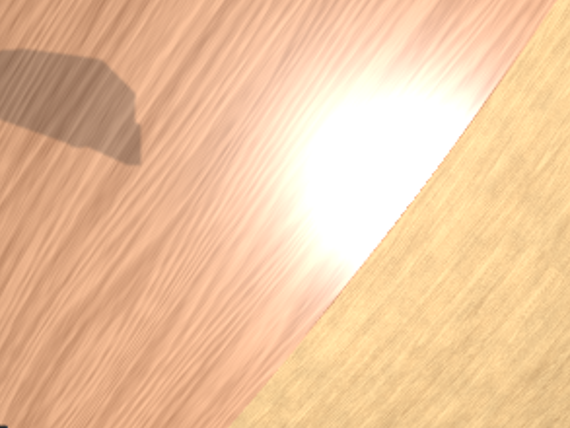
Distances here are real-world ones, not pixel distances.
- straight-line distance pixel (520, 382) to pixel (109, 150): 1.29 m
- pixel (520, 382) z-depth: 1.31 m
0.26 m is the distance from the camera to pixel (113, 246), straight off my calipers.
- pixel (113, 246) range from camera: 0.26 m
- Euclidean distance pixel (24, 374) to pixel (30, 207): 0.09 m
